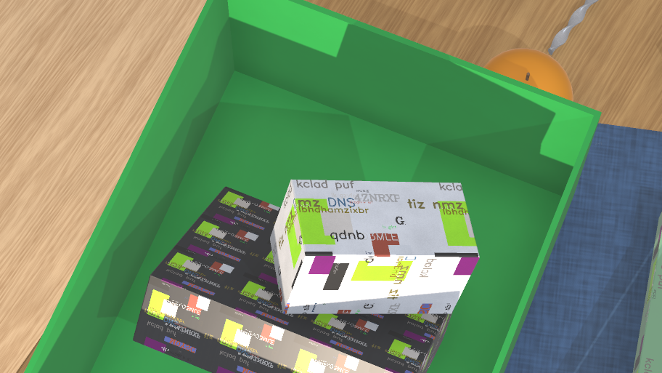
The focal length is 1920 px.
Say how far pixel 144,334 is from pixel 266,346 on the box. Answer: 0.09 m
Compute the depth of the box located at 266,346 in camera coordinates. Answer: 1.35 m
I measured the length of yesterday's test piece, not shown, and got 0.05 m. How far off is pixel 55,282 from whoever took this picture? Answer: 2.4 m
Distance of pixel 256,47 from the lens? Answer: 1.52 m
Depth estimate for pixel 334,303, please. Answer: 1.36 m
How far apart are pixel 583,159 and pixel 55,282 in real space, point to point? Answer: 1.13 m
